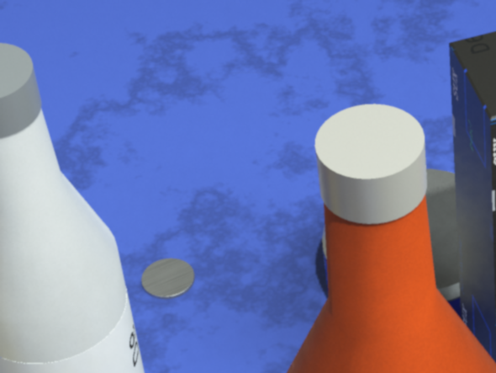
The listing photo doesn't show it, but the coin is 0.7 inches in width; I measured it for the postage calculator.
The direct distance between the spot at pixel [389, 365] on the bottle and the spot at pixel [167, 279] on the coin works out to 10.3 inches.
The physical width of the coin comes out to 0.7 inches.
